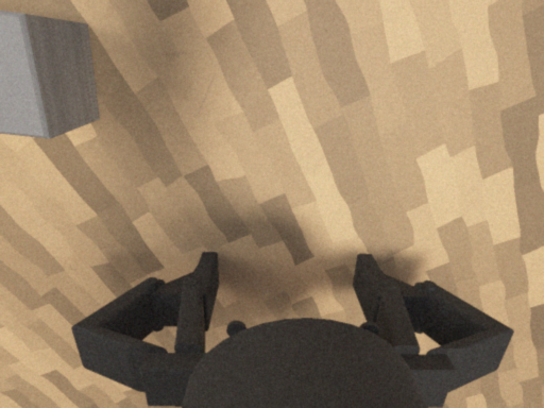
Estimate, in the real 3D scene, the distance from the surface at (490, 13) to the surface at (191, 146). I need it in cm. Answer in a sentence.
My estimate is 10.8 cm.
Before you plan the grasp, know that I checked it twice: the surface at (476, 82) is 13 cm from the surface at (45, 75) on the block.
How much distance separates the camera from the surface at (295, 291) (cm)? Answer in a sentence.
The depth is 14.4 cm.
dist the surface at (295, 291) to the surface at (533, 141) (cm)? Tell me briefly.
Straight line: 11.1 cm.
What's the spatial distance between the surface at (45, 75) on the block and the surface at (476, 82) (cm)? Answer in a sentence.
That's given as 13 cm.
